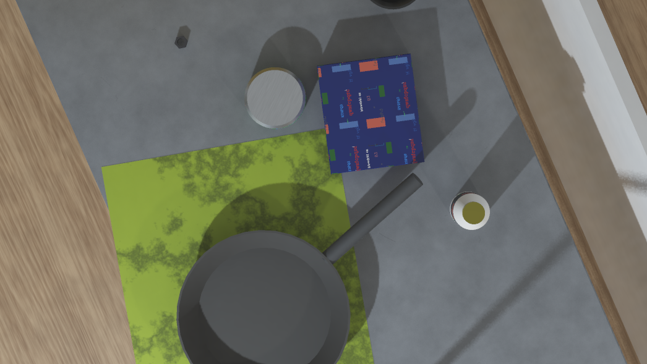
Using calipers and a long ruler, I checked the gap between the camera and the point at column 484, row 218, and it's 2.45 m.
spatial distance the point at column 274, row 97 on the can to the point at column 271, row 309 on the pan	0.3 m
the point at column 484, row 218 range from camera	2.45 m
